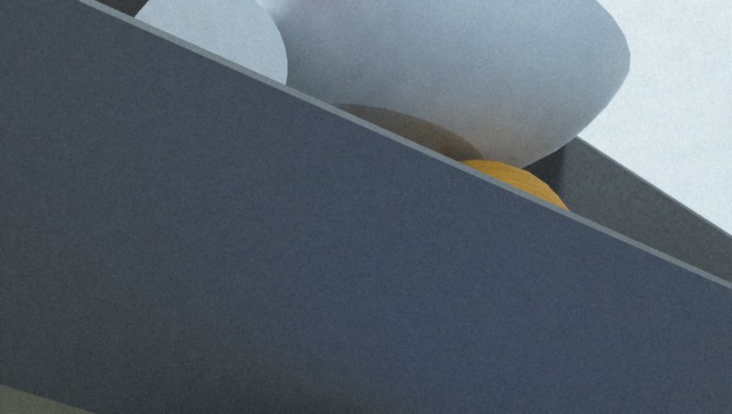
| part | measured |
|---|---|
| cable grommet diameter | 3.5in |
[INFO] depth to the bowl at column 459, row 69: 12.7in
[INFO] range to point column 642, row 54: 120.7in
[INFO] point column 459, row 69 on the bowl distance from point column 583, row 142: 7.4in
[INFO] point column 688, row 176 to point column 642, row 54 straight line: 14.6in
